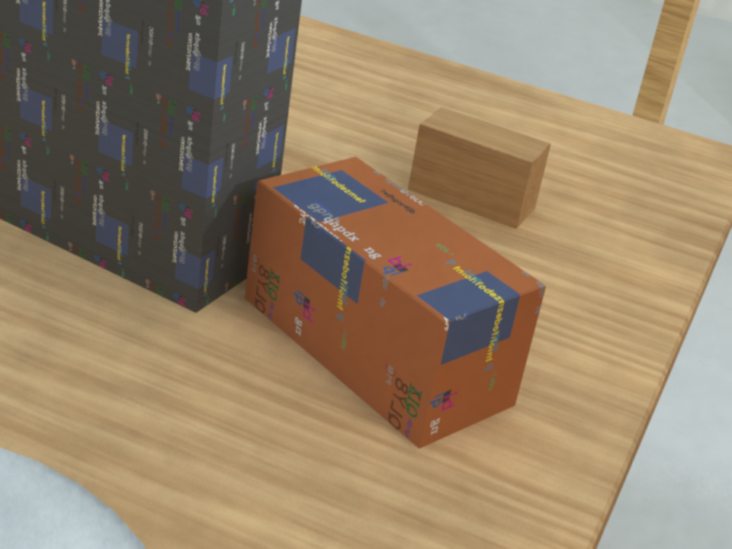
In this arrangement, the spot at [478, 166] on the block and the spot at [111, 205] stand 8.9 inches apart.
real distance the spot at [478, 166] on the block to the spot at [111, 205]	8.9 inches
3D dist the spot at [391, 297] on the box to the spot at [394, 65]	16.6 inches
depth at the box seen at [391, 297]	21.2 inches
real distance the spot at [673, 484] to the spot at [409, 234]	46.2 inches
